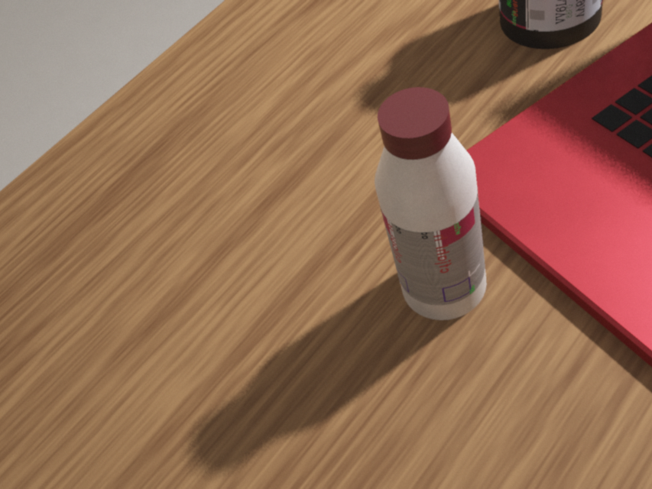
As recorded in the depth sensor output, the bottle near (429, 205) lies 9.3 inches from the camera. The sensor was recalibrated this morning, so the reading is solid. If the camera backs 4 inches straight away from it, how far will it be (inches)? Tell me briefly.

That comes to 13.3 inches.

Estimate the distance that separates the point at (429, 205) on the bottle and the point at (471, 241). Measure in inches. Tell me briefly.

Straight line: 1.2 inches.

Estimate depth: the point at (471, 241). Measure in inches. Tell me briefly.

10.1 inches from the camera.

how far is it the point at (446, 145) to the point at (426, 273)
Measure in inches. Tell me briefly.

I get 2.1 inches.

